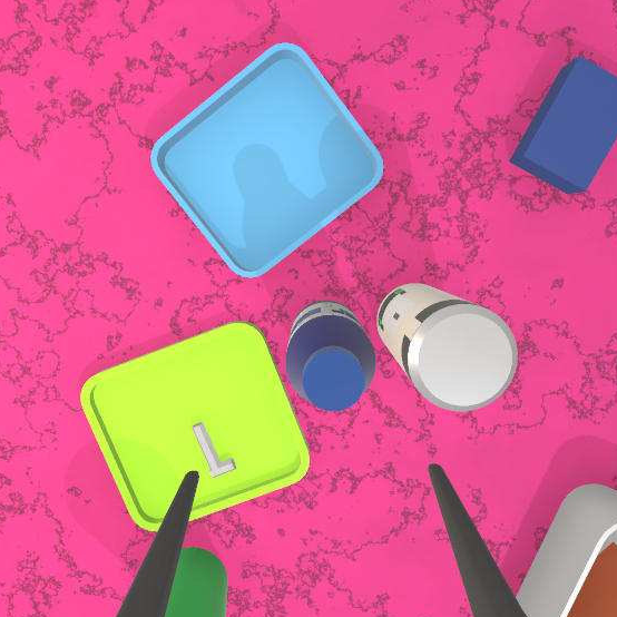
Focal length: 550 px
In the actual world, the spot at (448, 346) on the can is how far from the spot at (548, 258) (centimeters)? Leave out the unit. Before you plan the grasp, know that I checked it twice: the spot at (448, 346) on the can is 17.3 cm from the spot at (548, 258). 17.3
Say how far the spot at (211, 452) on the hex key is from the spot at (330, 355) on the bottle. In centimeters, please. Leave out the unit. 17.5
